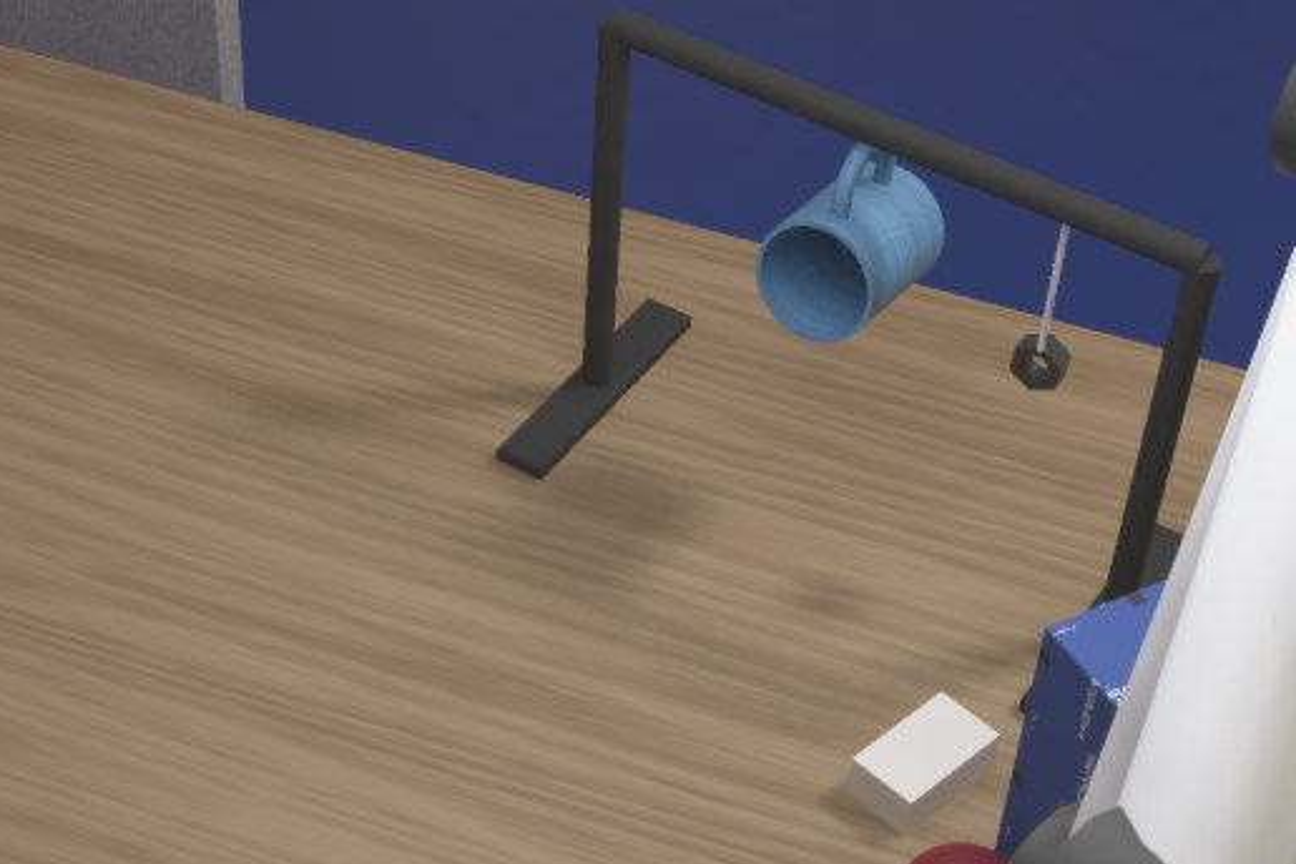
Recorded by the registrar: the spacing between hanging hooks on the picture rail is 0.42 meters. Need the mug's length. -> It comes to about 0.1 meters.
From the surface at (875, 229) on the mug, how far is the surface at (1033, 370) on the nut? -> About 0.11 meters.
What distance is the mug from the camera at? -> The depth is 1.42 meters.
